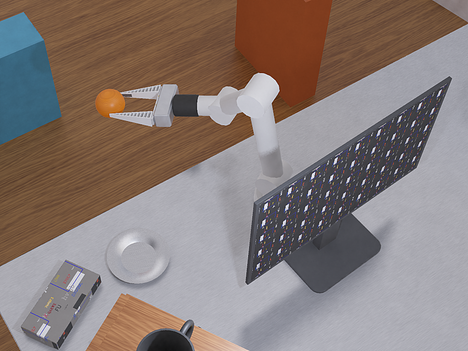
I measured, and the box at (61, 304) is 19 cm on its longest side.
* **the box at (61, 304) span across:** 9.8 cm
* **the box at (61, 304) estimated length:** 19 cm
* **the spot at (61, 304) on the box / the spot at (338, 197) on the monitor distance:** 66 cm
